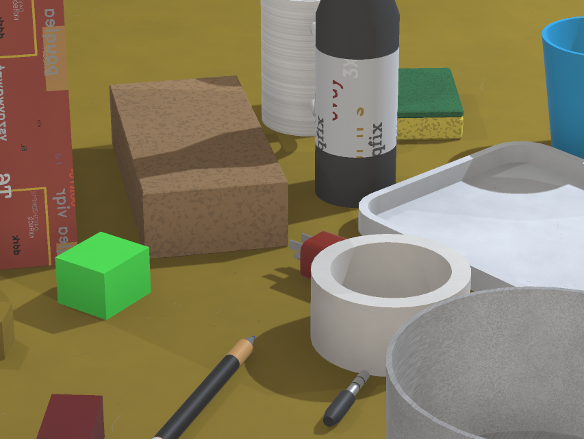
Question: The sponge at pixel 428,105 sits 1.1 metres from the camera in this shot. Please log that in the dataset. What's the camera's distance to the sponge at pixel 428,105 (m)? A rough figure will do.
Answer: 1.1 metres

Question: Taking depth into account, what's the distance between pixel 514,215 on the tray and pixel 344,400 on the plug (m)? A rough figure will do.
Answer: 0.22 metres

